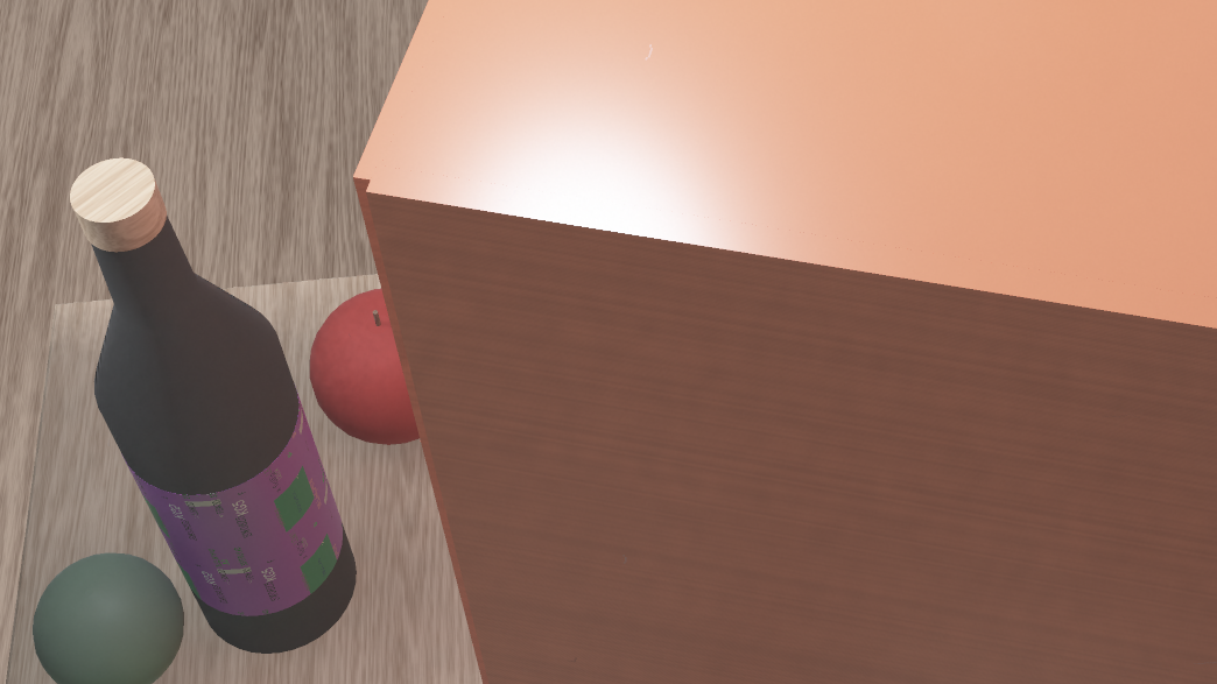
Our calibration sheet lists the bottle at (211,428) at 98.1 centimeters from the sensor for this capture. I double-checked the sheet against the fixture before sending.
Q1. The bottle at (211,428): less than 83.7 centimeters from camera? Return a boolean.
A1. False

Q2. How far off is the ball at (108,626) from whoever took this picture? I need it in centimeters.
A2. The depth is 110.5 centimeters.

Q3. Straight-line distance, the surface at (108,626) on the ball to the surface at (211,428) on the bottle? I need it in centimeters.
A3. I get 20.5 centimeters.

